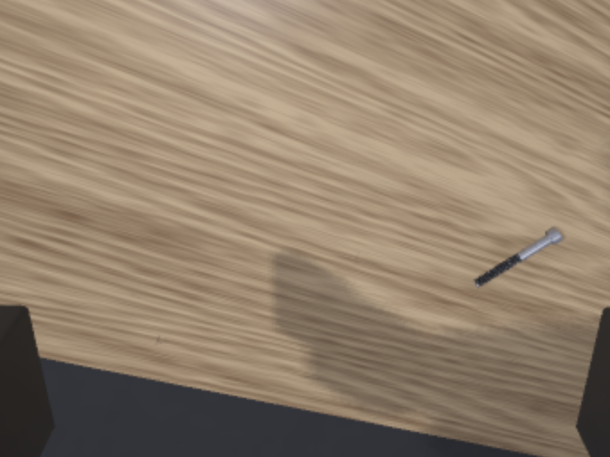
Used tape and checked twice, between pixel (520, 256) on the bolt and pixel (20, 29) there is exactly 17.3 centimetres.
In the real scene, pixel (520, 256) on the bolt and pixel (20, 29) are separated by 17.3 centimetres, point to point.
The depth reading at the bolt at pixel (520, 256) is 21.8 centimetres.
